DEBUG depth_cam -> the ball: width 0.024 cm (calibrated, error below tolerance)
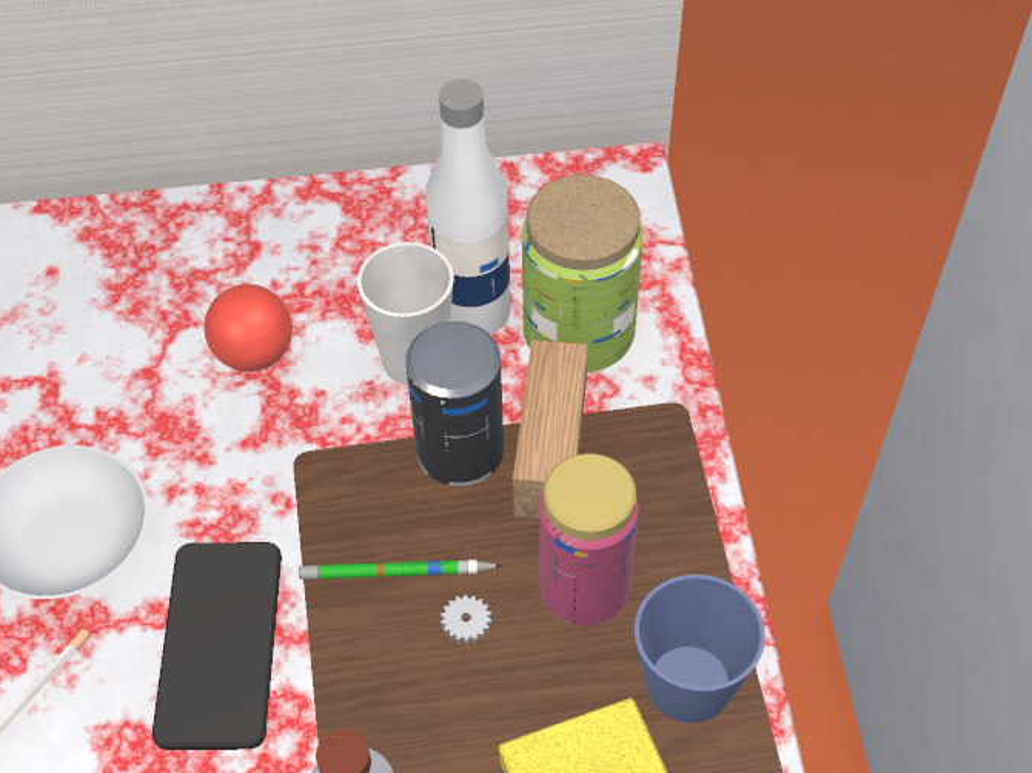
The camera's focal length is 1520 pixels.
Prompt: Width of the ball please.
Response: I think there's been a mix-up: it looks like 6.6 cm, not 0.024 cm.

